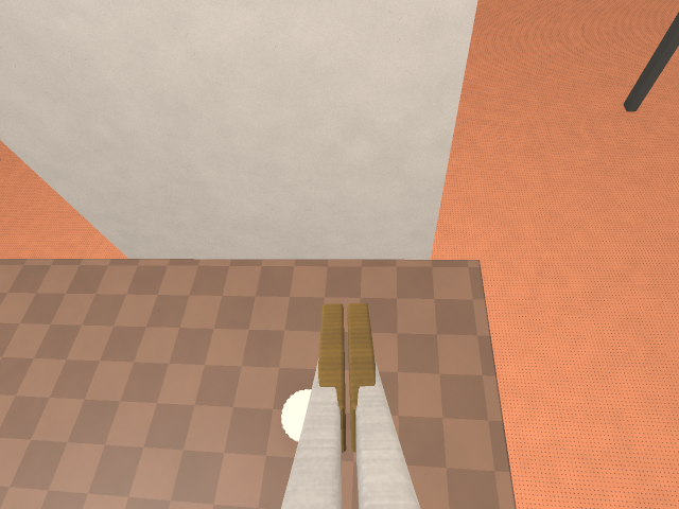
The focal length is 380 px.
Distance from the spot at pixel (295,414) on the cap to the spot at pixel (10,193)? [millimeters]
2105 millimetres
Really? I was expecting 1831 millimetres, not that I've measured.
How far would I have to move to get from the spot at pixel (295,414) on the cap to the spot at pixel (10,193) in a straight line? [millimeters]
2105 millimetres
